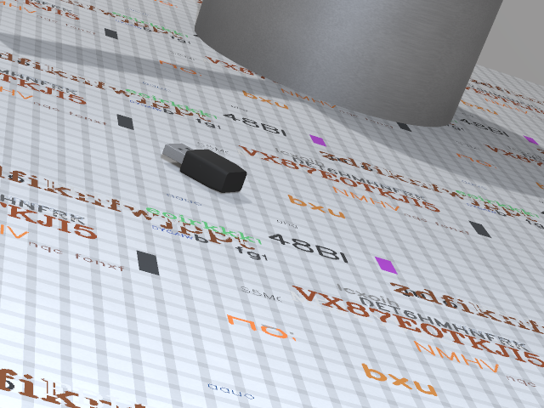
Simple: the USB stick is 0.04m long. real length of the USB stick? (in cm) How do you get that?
Physical size = 4.0 cm, as given
So the length is 4.0 cm.
